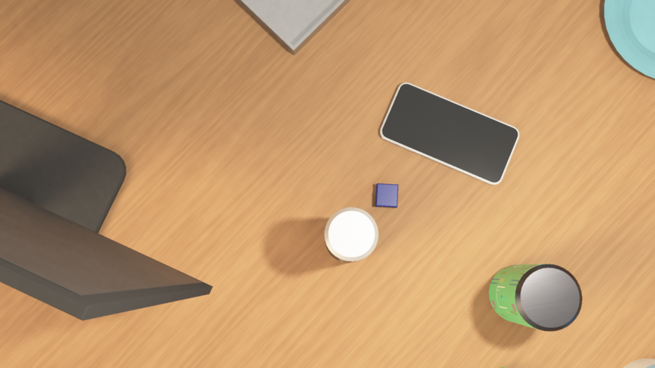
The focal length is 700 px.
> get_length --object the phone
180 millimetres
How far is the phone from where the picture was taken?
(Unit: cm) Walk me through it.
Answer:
Physical size ~ 18.0 cm (given)
Opposite edges: (389, 108), (509, 158)
Apparent size = sqrt((509 - 389)**2 + (158 - 108)**2) = 130 px
Distance = focal length * physical size / apparent size = 700 * 18.0 / 130 = 96.9 cm
